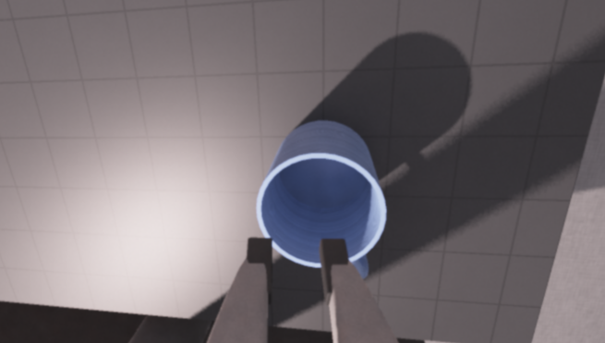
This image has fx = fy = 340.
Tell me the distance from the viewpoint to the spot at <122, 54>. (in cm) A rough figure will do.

I'd estimate 29 cm.

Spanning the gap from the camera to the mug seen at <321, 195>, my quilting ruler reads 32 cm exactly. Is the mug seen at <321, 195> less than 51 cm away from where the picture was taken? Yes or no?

Yes

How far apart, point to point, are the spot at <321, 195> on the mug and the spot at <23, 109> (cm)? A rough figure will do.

Straight line: 30 cm.

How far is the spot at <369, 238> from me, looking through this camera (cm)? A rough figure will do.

That's 24 cm.

